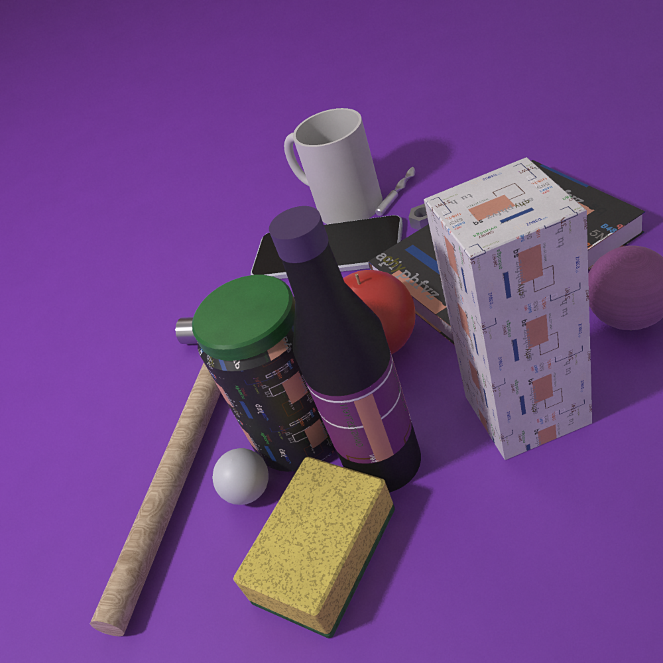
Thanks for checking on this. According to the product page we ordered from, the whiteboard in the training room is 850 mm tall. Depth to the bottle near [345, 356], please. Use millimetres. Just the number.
434
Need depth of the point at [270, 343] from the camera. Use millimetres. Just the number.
474
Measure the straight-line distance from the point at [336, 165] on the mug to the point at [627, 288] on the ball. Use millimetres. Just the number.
323
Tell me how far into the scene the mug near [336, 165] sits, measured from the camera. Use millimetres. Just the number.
731
